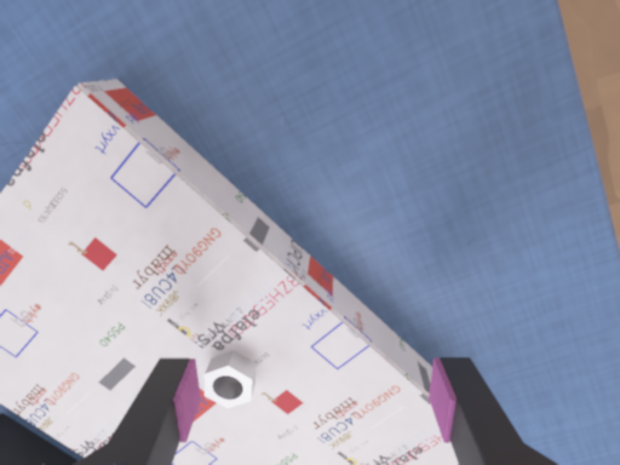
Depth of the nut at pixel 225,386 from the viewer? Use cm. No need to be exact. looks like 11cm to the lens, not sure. around 15cm
